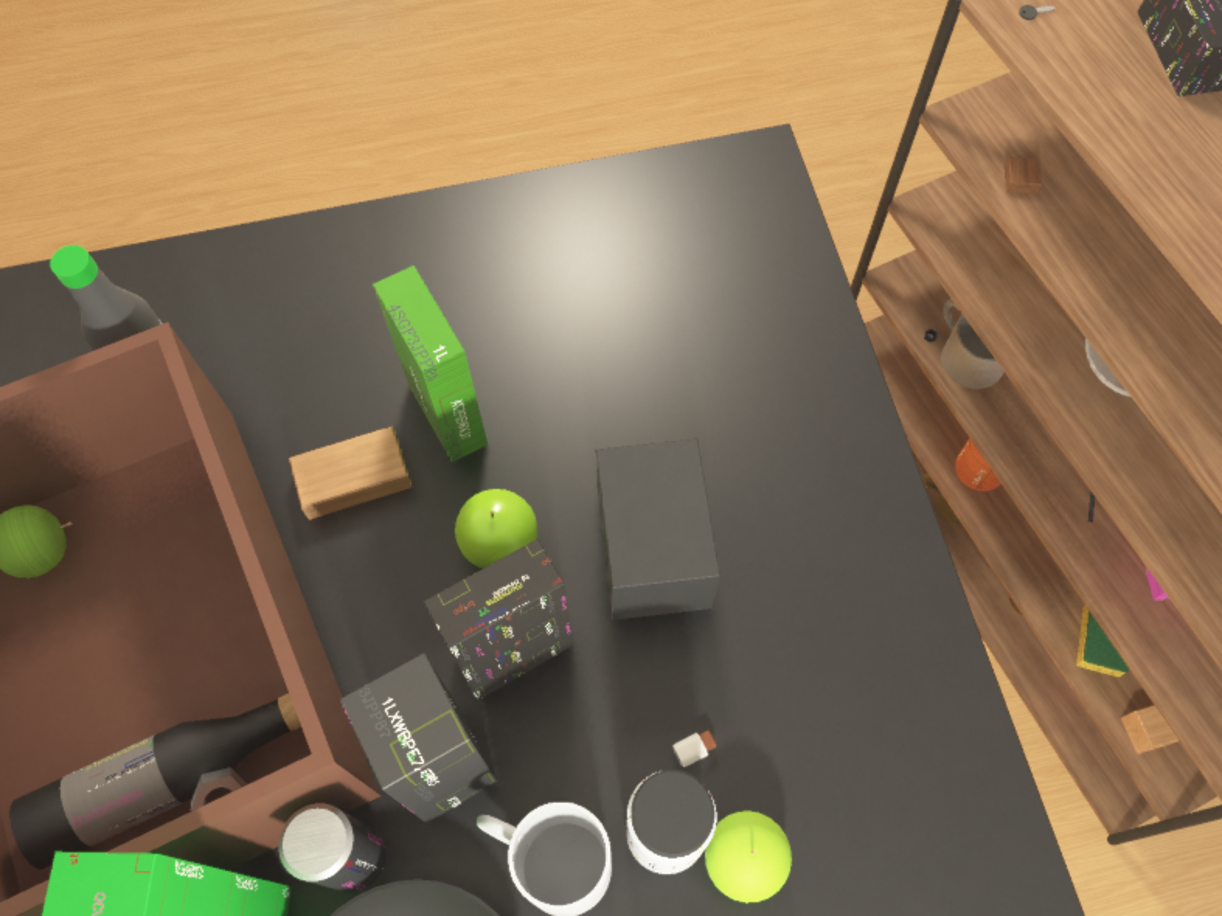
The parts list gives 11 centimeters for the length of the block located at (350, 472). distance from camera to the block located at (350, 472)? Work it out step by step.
Real span = 11.0 cm (as stated)
Edges: (297, 489), (402, 456)
Span in pixels = √((402 − 297)² + (489 − 456)²) = 110 px
Focal length ≈ 1130 px
Depth = focal length × real span ÷ span in pixels = 1130 × 11.0 ÷ 110 = 113.0 cm
